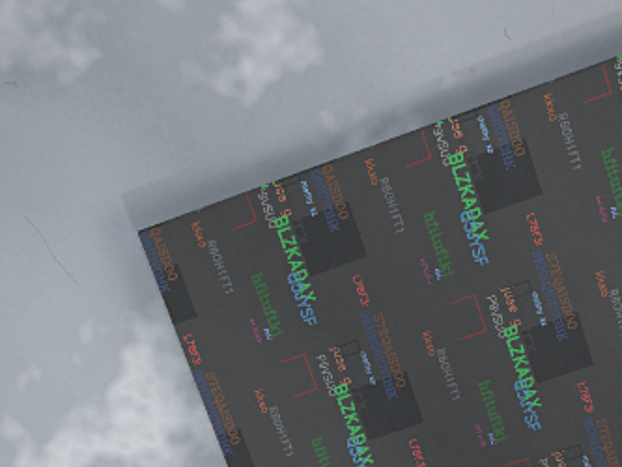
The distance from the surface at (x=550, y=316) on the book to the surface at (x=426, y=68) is 9.4 cm.
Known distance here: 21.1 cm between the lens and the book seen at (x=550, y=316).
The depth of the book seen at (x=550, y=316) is 21.1 cm.
